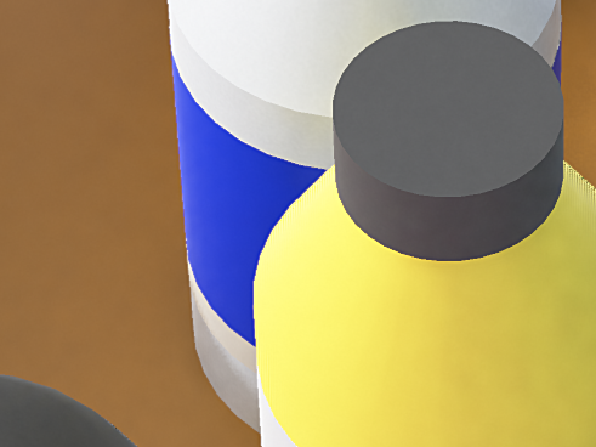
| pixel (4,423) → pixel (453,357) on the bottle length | 7 centimetres |
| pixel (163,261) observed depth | 84 centimetres |
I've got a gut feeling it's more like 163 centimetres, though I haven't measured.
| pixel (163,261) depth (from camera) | 84 centimetres |
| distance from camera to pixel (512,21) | 75 centimetres |
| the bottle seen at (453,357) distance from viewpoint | 70 centimetres |
